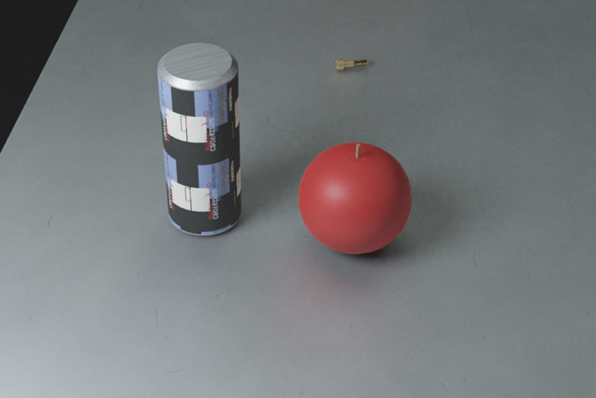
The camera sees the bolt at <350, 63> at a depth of 96.7 cm.
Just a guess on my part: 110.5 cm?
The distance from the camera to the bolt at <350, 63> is 96.7 cm.
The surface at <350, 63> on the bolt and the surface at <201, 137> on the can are 26 cm apart.
